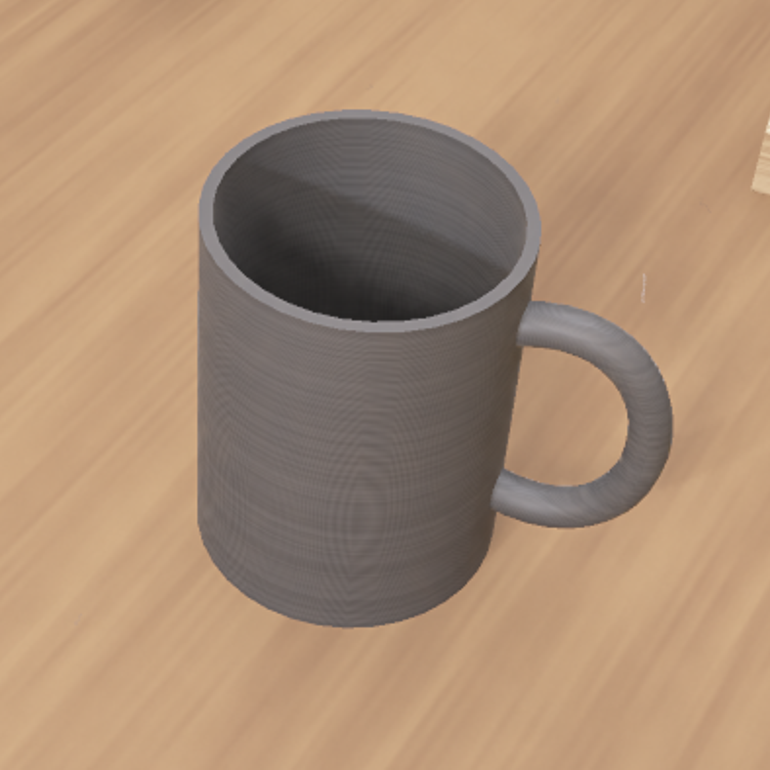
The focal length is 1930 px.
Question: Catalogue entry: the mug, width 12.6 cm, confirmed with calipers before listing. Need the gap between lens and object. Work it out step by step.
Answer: Physical span ~ 12.6 cm, as given
Endpoints: (198, 368), (657, 368)
Span in the image = 657 - 198 = 459 px
Distance = focal length * physical span / span in the image = 1930 * 12.6 / 459 = 53.0 cm
